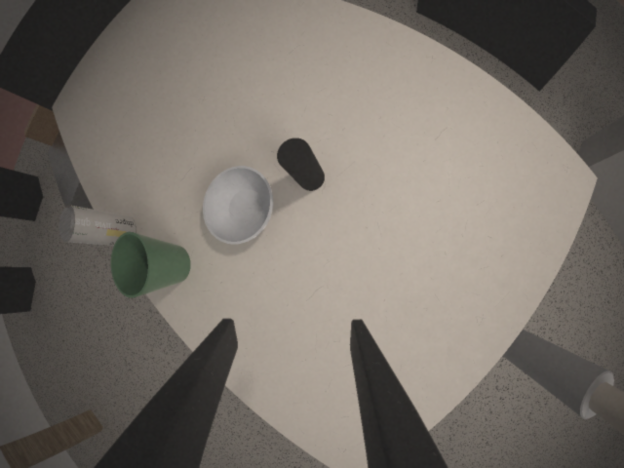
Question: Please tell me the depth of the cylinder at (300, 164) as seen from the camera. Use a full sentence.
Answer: The cylinder at (300, 164) sits 24.9 cm from the camera.

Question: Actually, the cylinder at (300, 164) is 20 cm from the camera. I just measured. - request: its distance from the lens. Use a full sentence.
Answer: The z-distance from the camera to the cylinder at (300, 164) is 20 cm.

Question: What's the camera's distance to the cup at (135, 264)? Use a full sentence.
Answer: The camera is separated from the cup at (135, 264) by 25.5 cm.

